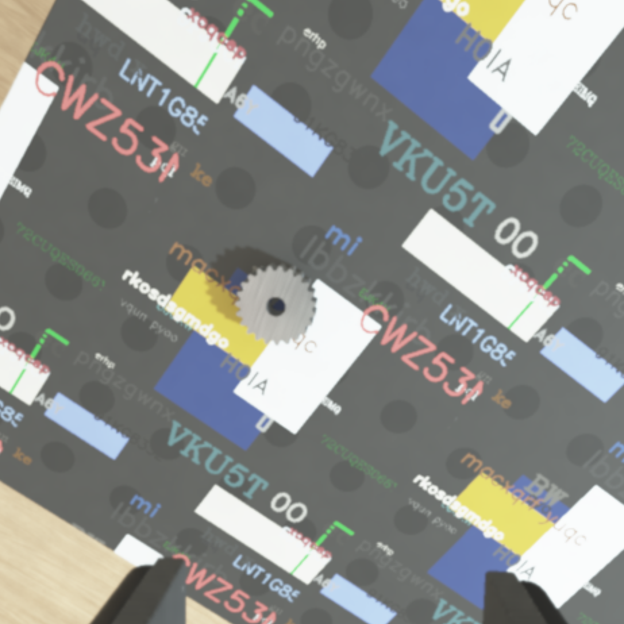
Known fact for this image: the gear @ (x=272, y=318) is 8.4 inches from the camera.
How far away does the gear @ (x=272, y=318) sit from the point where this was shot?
8.4 inches.

